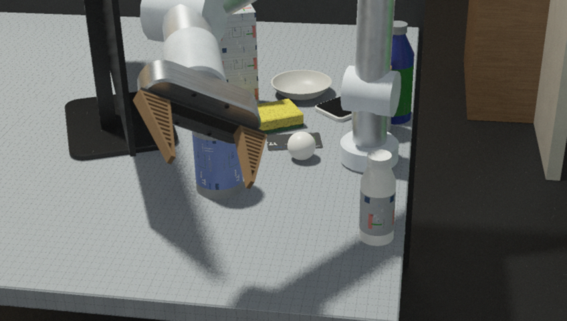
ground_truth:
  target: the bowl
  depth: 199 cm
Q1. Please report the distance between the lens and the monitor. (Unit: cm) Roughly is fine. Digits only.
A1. 186

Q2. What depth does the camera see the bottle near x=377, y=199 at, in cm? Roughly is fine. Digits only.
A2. 137

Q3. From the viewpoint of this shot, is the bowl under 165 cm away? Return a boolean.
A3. false

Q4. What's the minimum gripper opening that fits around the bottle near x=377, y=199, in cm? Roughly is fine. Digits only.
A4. 6

